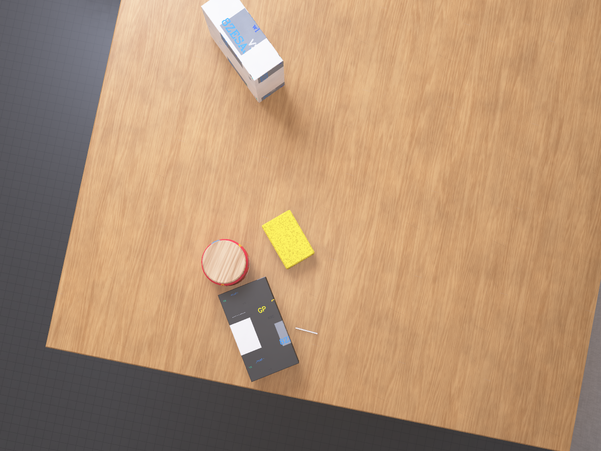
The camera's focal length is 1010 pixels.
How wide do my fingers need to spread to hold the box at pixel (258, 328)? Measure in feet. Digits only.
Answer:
0.3
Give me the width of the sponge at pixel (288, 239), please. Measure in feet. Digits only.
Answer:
0.2
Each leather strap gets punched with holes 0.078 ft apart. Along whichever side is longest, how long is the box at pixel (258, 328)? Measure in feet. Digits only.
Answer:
0.5
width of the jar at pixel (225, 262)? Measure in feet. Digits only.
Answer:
0.3
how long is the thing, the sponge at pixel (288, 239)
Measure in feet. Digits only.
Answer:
0.3
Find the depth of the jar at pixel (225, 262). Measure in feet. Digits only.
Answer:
5.8
